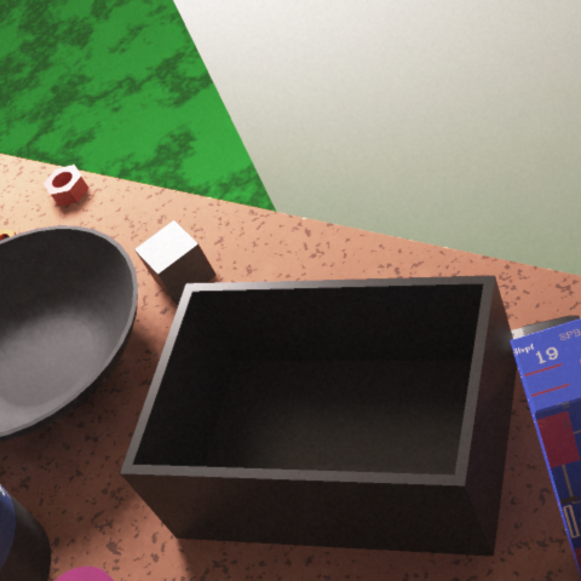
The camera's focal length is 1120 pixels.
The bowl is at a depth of 73 cm.
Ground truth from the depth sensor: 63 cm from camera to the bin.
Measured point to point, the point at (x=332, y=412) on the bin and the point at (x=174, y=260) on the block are 15 cm apart.
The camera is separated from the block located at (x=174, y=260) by 70 cm.
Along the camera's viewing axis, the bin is 63 cm out.
